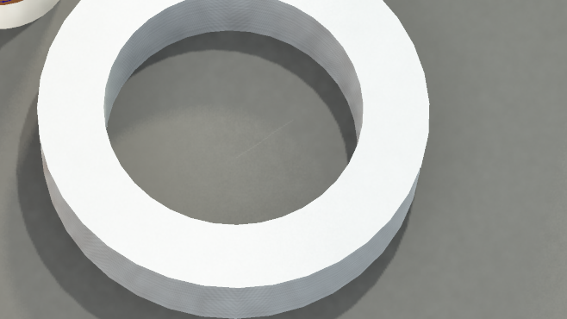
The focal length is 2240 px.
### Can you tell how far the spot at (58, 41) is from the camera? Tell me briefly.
It's 662 mm away.

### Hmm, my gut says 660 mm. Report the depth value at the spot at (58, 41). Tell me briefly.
I'd say 662 mm.

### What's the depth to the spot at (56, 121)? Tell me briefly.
651 mm.

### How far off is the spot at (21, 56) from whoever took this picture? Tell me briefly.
About 686 mm.

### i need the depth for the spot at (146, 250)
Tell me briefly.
Its depth is about 634 mm.

